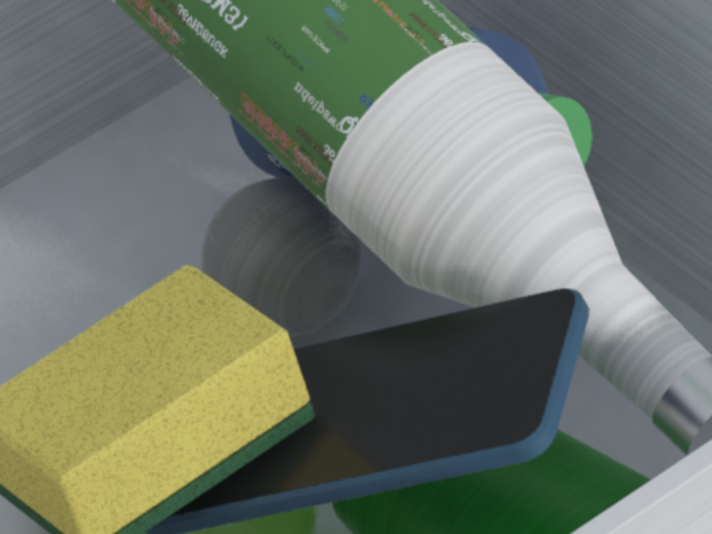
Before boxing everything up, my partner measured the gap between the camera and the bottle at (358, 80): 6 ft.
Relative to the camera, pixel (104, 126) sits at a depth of 7 ft.
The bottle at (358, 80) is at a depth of 6 ft.
